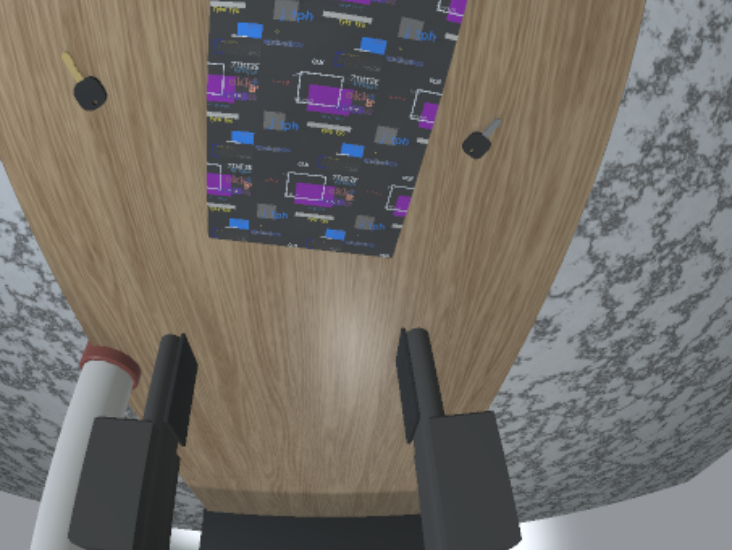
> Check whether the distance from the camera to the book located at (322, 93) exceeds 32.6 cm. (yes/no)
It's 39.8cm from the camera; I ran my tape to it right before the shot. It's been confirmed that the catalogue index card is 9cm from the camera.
Yes.
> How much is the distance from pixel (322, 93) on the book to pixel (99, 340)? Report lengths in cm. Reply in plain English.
61.9 cm
